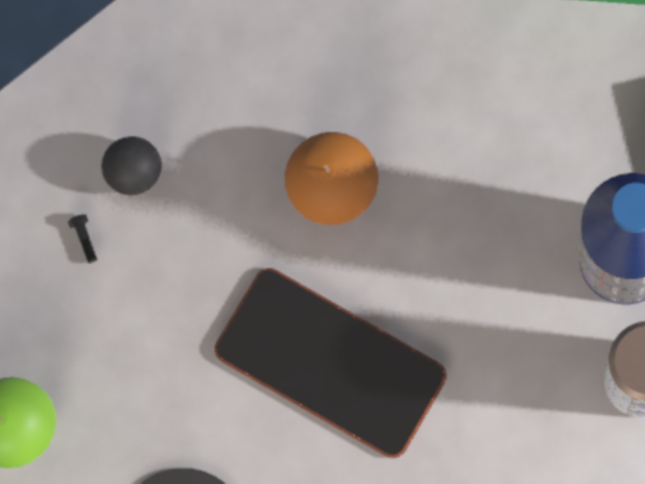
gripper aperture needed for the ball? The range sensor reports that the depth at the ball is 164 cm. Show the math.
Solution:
Distance = 164.0 cm (your figure)
Edge pixels: (101, 165), (160, 165)
Size in the image = 160 - 101 = 59 px
Focal length ≈ 2310 px
Actual size = distance · size in the image / focal length = 164.0 · 59 / 2310 = 4.2 cm
